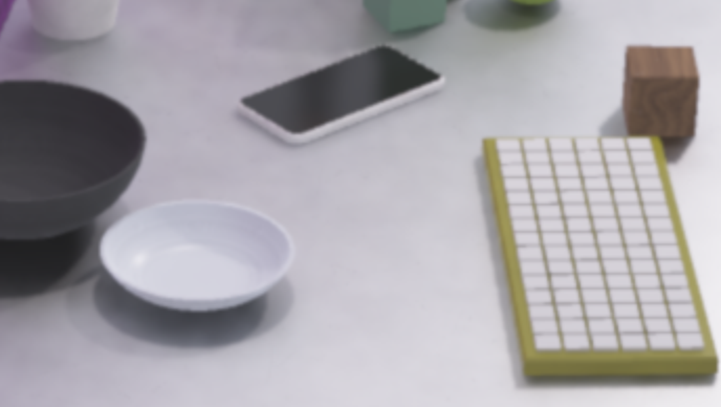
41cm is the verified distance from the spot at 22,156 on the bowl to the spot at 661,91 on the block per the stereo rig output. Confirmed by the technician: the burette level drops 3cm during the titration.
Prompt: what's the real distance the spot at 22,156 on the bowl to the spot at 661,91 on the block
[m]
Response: Based on your figure, 0.41 meters.

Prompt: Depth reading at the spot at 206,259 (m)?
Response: The camera is 2.35 meters from the spot at 206,259.

